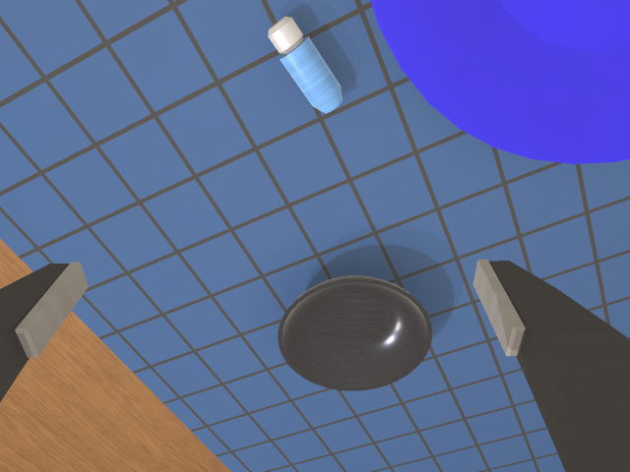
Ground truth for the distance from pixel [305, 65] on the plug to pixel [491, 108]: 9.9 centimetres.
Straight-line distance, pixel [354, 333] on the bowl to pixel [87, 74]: 24.3 centimetres.
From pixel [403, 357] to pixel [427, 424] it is 11 centimetres.
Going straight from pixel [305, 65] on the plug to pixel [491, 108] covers 9.9 centimetres.
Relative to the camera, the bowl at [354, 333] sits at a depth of 34.9 centimetres.
